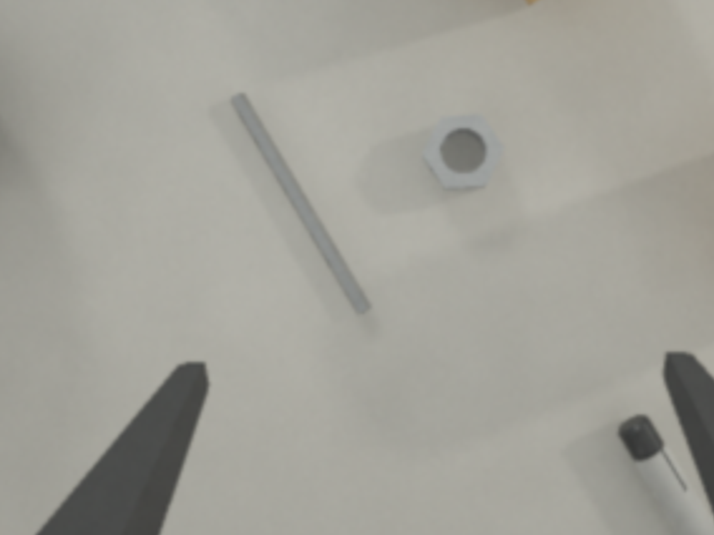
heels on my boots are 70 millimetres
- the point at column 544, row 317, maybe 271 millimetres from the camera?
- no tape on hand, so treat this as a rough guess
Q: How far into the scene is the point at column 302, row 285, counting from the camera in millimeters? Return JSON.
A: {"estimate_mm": 215}
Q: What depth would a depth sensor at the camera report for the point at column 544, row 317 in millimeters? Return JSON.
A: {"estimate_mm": 208}
